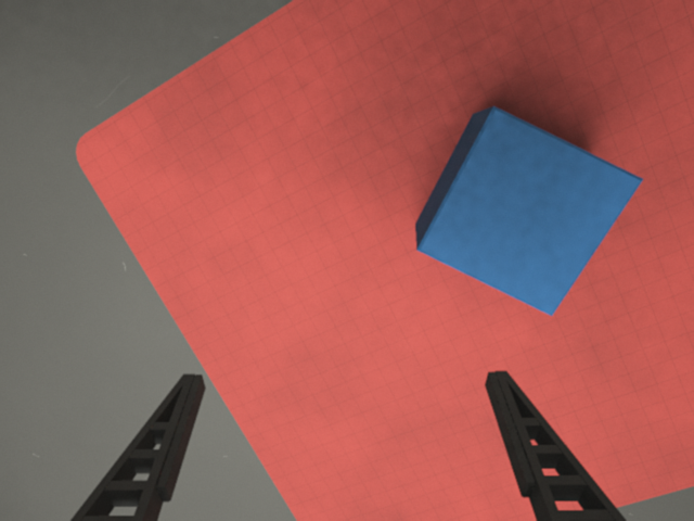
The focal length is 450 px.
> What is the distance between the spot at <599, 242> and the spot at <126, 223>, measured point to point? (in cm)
21.3cm
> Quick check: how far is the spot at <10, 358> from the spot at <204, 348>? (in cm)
12.1cm
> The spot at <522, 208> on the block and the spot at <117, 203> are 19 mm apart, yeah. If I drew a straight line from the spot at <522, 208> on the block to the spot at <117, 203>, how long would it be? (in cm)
19 mm can't be right. It looks like about 19.1cm.
